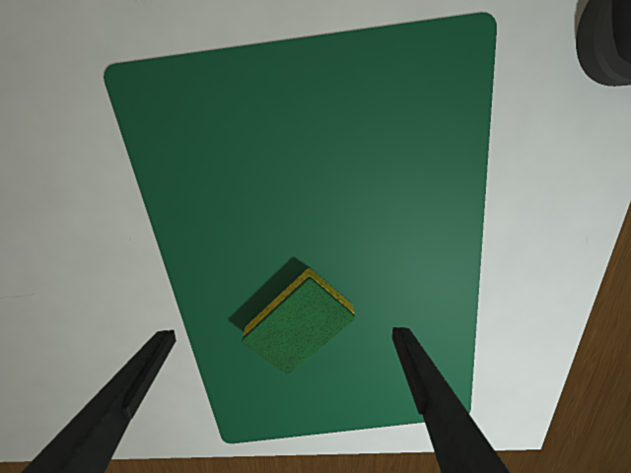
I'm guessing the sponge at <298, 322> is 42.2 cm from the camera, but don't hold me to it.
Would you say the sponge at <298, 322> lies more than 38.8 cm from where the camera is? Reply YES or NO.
NO
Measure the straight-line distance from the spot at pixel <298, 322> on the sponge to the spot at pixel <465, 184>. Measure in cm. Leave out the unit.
21.2
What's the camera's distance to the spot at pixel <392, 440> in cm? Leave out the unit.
43
